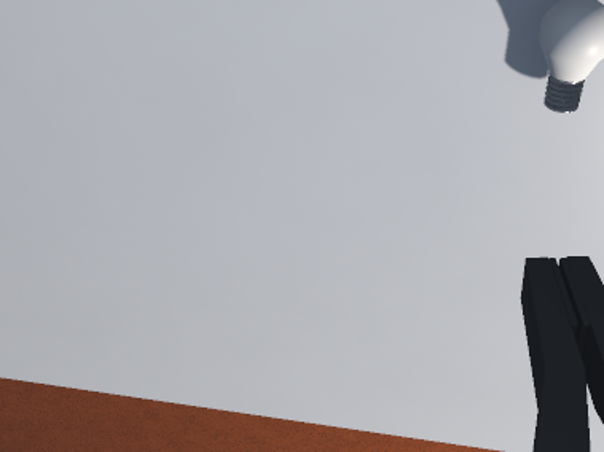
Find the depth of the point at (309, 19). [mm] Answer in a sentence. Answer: The depth of the point at (309, 19) is 213 millimetres.
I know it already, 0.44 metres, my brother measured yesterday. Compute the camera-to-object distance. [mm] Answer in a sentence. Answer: The depth of the point at (309, 19) is 440 millimetres.
